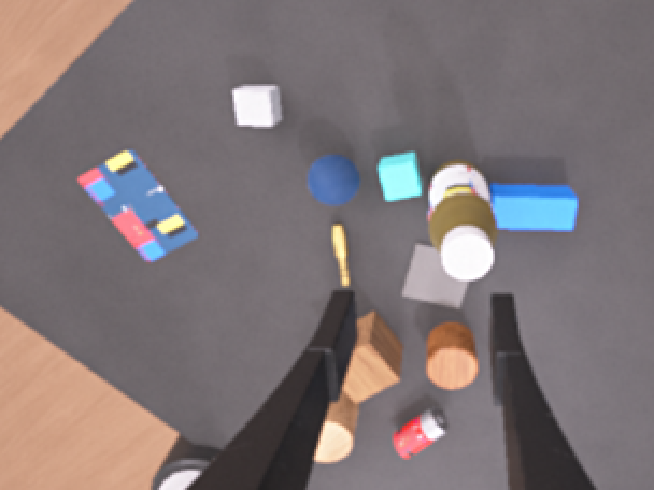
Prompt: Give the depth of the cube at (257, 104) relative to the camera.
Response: Approximately 371 mm.

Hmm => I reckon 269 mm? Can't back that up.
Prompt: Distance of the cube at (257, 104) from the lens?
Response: Approximately 371 mm.

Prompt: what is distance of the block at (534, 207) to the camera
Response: Approximately 355 mm.

